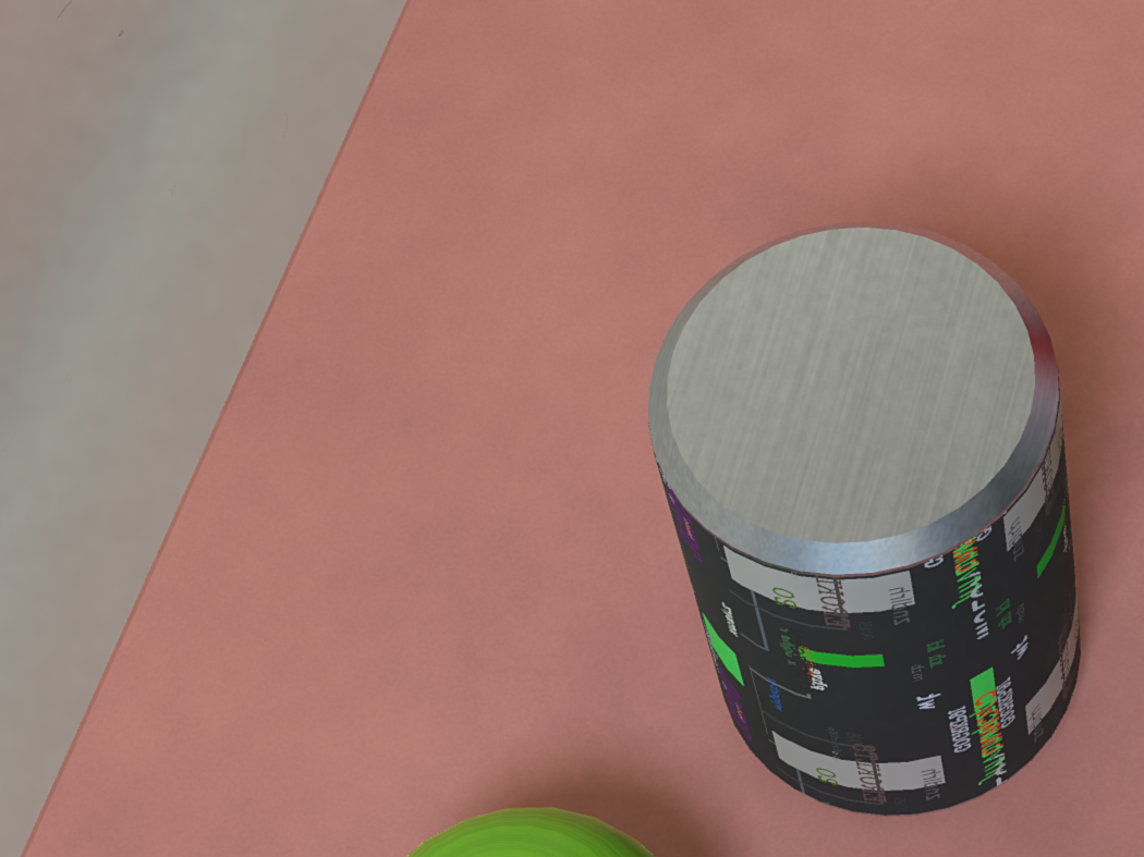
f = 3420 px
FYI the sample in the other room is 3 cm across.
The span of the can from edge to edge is 7.2 cm.
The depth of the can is 59.5 cm.
